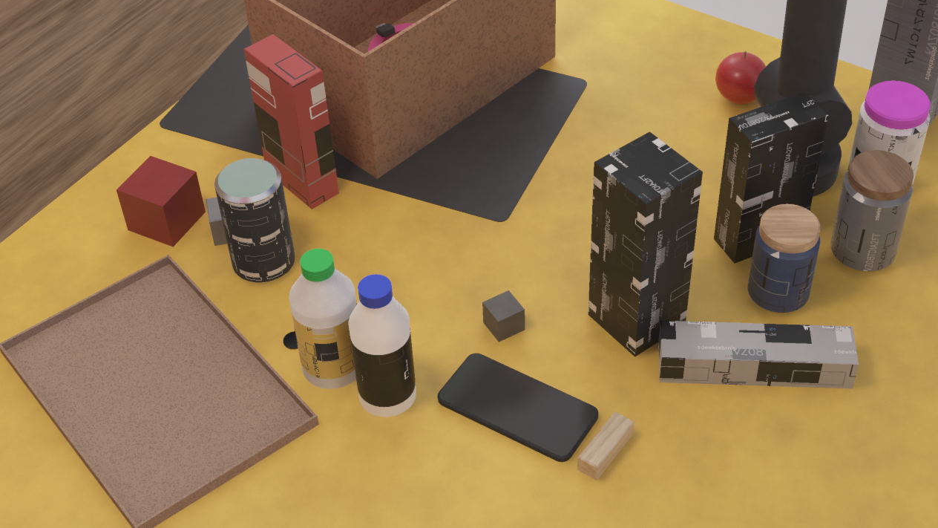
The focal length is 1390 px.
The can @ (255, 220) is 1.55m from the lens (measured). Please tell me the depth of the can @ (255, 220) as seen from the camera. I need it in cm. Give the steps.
Depth: about 155.0 cm (from the question)
No estimate is needed, so the answer is 155.0 cm.
